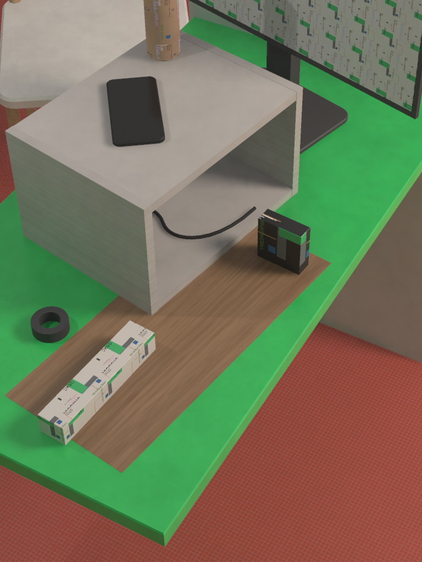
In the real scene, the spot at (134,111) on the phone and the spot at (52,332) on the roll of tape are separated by 0.35 m, point to point.
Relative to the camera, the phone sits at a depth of 1.74 m.
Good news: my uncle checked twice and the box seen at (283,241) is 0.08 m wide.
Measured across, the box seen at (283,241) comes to 0.08 m.
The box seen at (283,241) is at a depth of 1.69 m.
